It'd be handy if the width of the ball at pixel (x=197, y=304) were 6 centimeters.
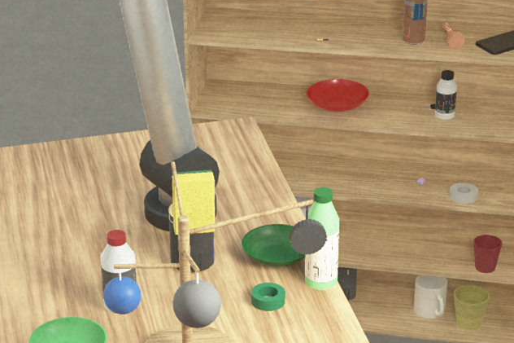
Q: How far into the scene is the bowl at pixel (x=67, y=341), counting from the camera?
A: 236 centimeters
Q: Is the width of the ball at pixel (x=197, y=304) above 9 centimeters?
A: No
